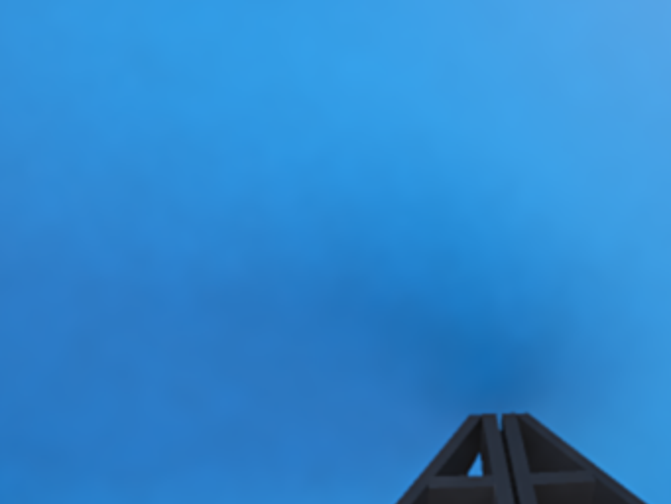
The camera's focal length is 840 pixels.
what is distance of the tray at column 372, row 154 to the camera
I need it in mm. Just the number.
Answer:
89
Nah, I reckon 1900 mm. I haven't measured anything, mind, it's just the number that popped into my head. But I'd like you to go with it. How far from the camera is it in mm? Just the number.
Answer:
89
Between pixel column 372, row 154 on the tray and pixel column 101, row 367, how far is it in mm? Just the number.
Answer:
47
